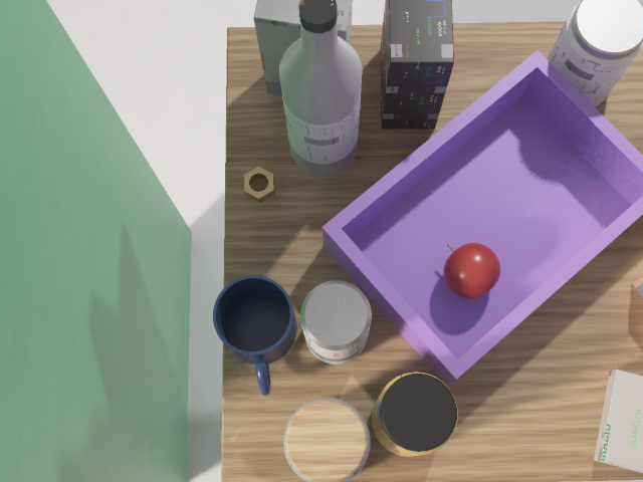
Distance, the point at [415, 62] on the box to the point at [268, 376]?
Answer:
Estimated: 344 mm.
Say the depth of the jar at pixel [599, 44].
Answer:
Depth: 846 mm.
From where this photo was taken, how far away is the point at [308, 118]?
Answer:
809 mm.
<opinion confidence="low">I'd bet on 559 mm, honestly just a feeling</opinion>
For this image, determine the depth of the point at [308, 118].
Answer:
Maybe 809 mm.
